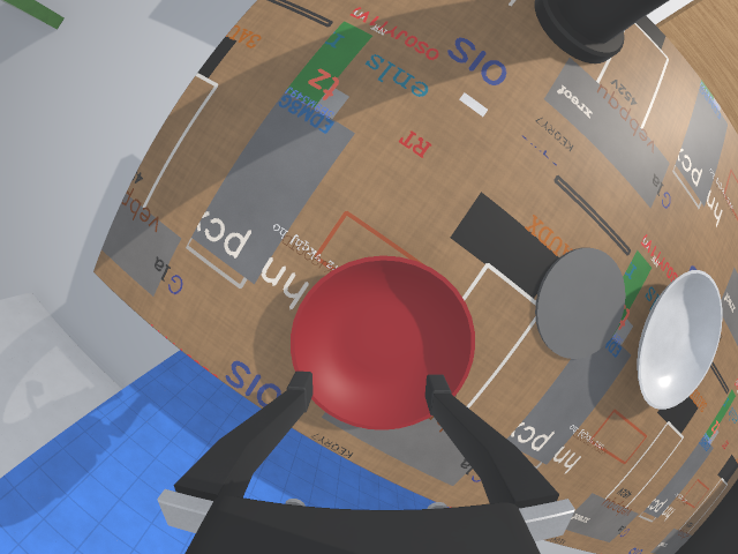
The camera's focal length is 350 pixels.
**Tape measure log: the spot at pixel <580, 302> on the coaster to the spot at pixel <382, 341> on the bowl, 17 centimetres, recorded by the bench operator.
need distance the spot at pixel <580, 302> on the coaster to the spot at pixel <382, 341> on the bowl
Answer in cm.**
17 centimetres

